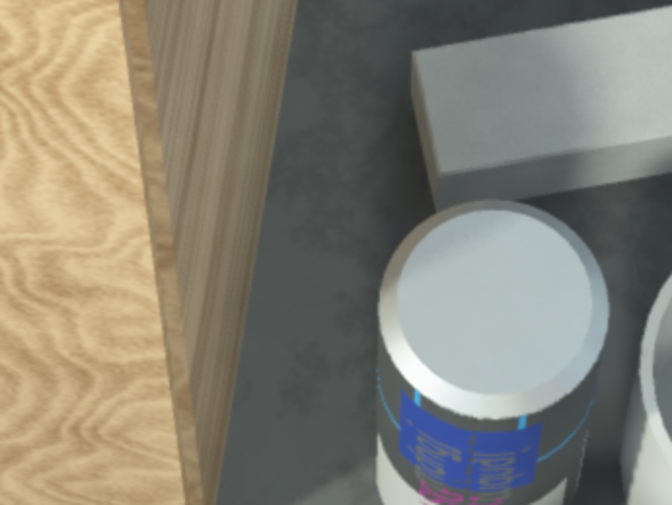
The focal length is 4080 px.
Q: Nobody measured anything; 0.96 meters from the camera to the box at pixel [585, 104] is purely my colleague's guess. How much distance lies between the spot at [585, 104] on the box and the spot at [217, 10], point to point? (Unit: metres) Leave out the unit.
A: 0.22
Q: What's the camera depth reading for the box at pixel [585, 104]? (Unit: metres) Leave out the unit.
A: 1.068
